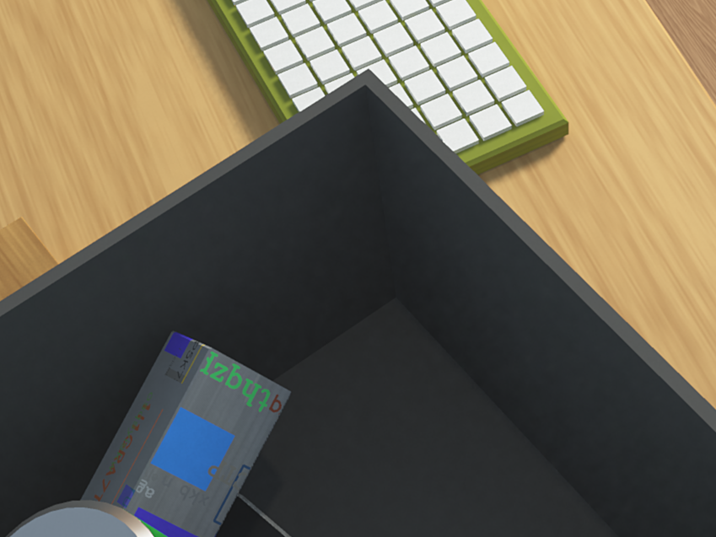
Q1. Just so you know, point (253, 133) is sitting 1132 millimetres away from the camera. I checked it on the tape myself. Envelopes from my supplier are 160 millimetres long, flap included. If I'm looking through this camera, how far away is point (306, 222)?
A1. approx. 946 millimetres

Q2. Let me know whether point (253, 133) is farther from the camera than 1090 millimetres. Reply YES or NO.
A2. YES

